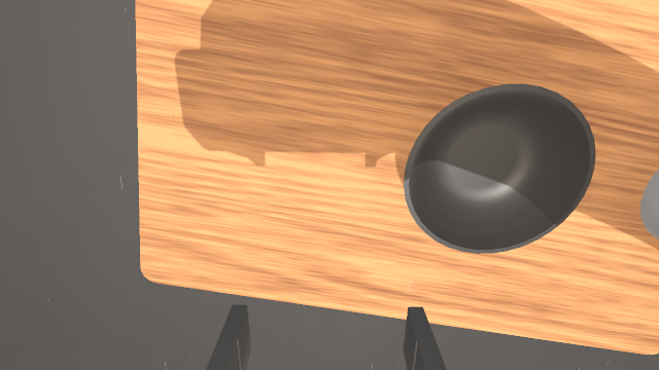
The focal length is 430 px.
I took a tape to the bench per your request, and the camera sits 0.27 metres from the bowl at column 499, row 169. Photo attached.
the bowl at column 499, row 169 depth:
0.27 metres.
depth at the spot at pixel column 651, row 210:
0.276 metres.
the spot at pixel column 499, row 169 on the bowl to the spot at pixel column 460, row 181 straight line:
0.025 metres.
